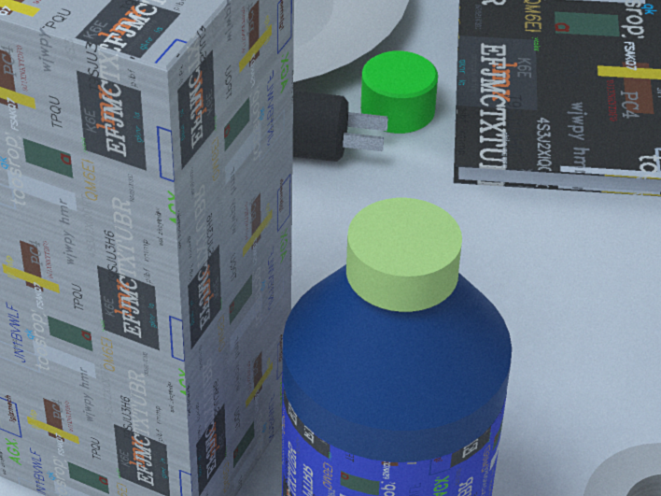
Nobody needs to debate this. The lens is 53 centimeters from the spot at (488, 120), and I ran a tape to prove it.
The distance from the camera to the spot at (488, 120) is 53 centimeters.
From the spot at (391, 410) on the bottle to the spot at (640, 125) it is 21.2 centimeters.
